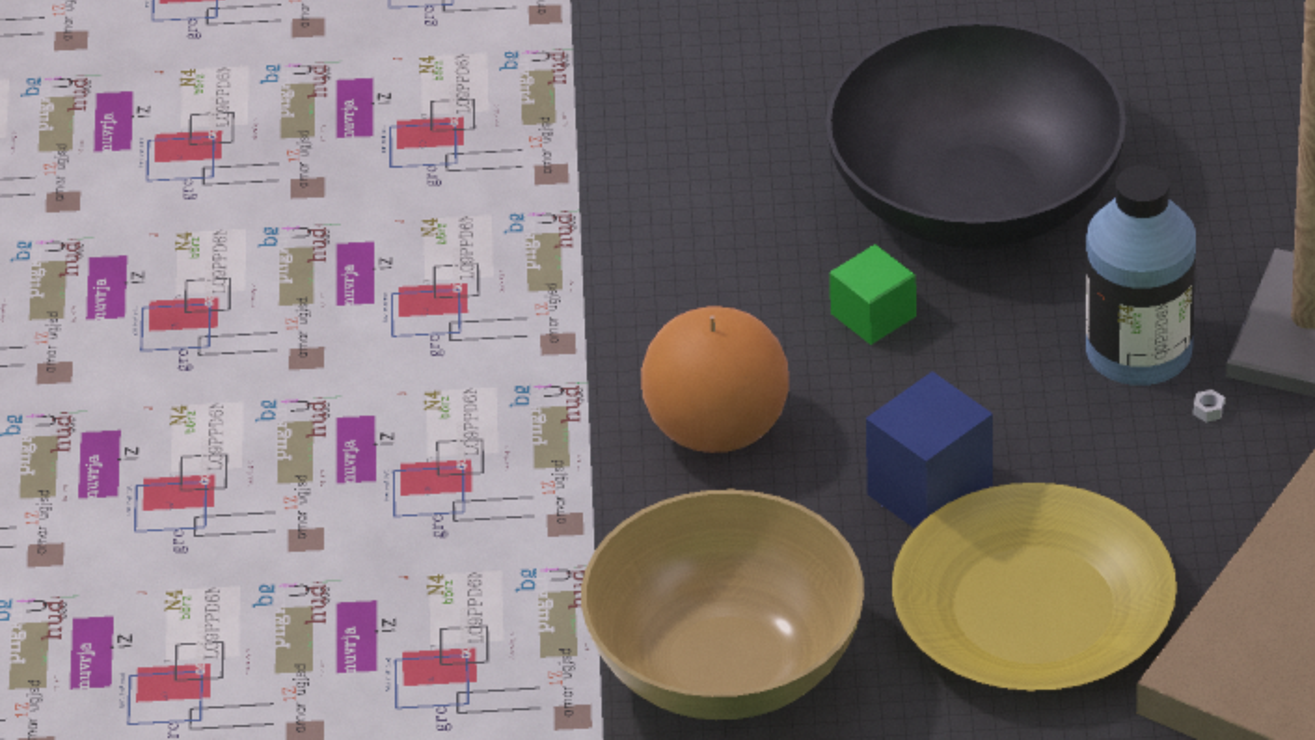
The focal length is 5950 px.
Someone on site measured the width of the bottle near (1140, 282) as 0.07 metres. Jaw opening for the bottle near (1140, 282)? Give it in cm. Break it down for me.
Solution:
Real size: about 7.0 cm, as given
So the width is 7.0 cm.
